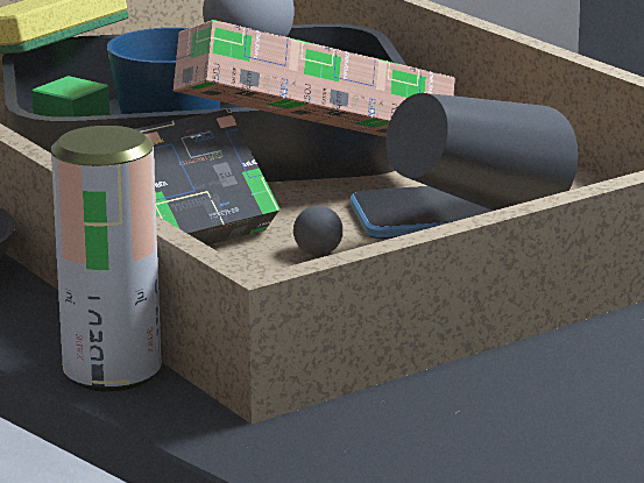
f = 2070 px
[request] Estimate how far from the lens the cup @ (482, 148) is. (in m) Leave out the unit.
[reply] 1.219
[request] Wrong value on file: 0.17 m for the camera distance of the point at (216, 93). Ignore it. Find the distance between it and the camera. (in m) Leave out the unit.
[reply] 1.285
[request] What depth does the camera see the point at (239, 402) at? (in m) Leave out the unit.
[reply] 1.067
